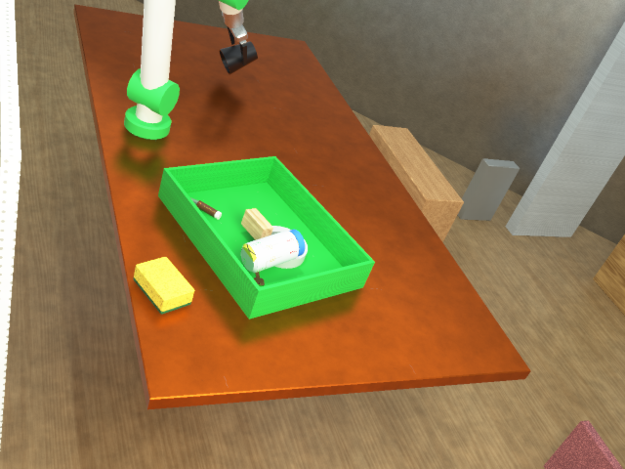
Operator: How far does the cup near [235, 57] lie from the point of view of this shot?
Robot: 2.06 meters
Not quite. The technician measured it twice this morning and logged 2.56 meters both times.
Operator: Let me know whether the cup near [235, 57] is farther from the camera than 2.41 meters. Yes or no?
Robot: Yes
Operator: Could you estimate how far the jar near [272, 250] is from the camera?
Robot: 1.76 meters
